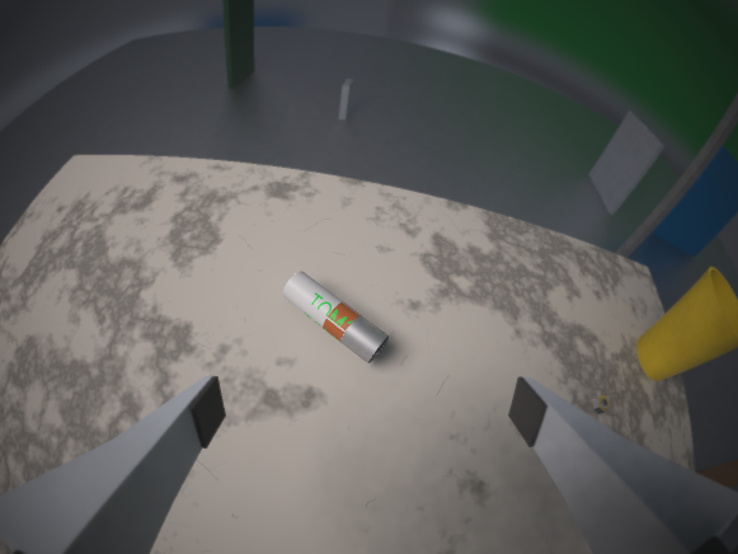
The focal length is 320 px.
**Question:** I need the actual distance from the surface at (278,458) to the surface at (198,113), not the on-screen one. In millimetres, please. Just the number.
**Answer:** 2210

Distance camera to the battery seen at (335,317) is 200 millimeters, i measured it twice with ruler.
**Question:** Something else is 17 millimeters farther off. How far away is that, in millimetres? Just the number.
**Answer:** 217

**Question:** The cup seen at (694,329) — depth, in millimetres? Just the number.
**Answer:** 176

